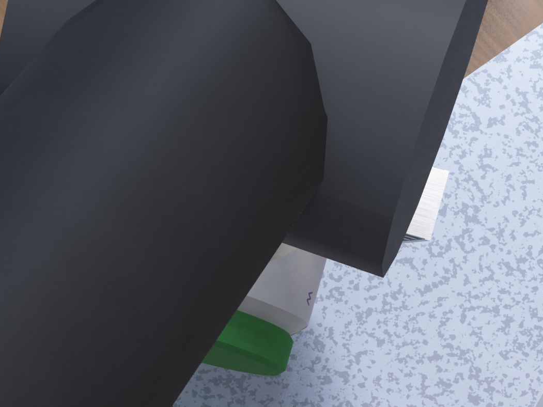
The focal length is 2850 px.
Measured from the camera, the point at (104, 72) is 66.8 cm away.
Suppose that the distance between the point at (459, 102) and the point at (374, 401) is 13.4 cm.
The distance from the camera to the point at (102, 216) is 62.9 cm.
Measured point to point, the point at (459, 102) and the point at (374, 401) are 13.4 cm apart.
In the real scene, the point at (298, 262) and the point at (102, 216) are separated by 40.2 cm, point to point.
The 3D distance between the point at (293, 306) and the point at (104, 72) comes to 36.8 cm.
